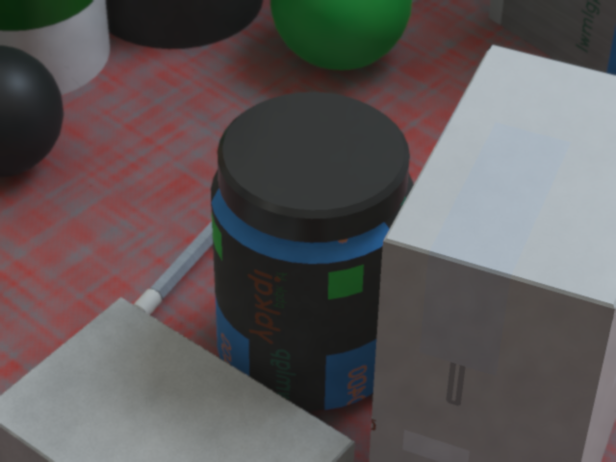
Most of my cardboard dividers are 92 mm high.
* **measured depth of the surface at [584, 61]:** 710 mm.
